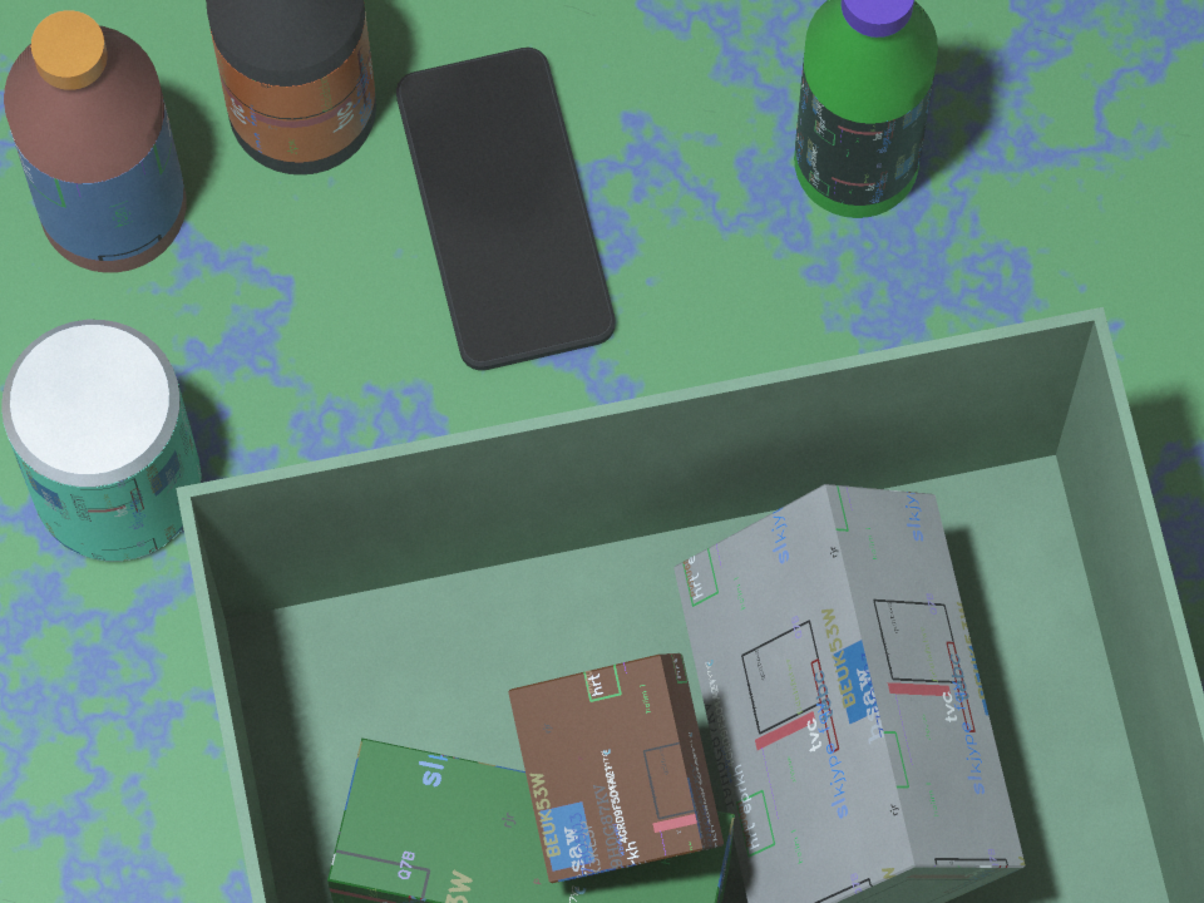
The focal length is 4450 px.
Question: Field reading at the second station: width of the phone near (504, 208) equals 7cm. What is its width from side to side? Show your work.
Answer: Physical size = 7.0 cm (from the question)
Answer: 7.0 cm
